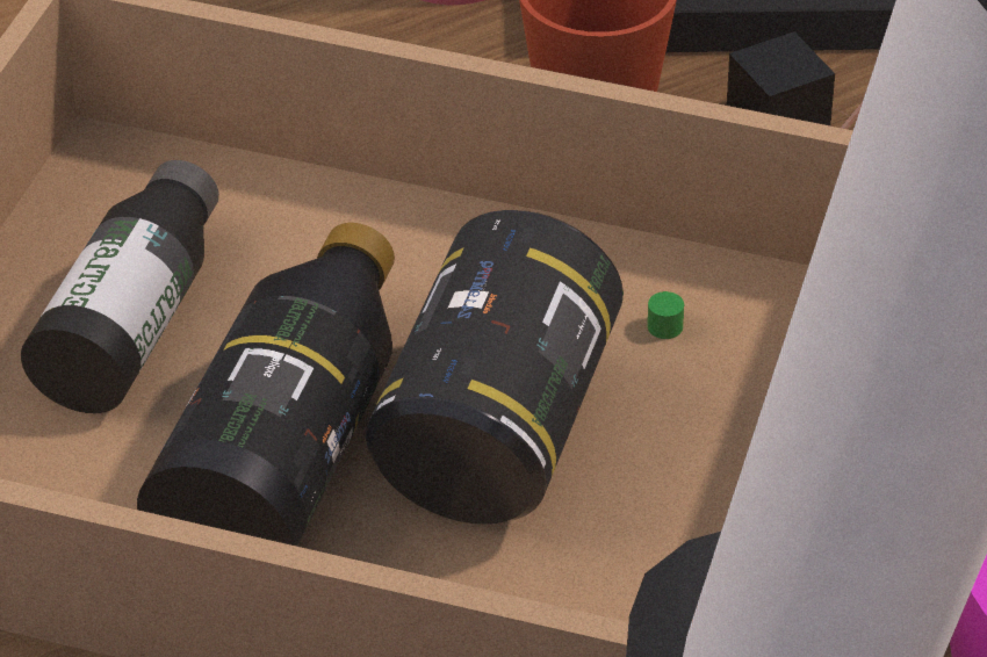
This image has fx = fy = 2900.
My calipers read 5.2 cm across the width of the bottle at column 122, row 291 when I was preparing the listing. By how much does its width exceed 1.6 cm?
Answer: 3.6 cm
